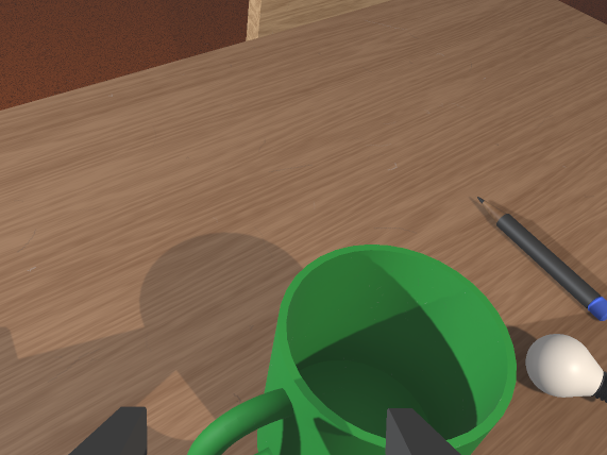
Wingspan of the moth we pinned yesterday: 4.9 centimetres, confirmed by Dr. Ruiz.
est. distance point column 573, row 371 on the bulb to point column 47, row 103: 36.7 centimetres
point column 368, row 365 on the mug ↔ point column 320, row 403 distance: 11.3 centimetres
